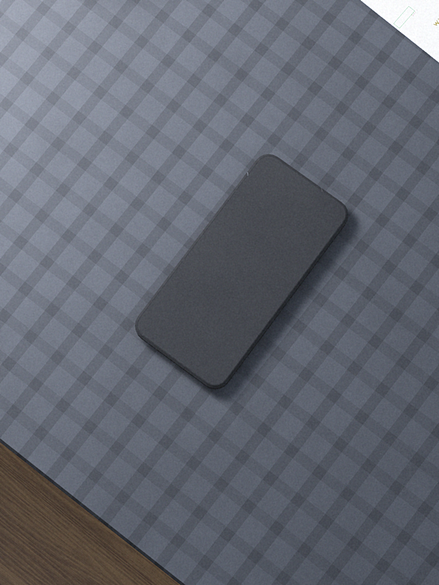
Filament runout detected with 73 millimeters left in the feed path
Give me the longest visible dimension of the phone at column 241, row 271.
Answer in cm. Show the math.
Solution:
Depth: about 104.2 cm
Edges: (173, 362), (309, 179)
Size in the image = sqrt((309 - 173)^2 + (362 - 179)^2) = 228 px
Focal length: about 1650 px
Actual size = depth * size in the image / focal length = 104.2 * 228 / 1650 = 14.4 cm
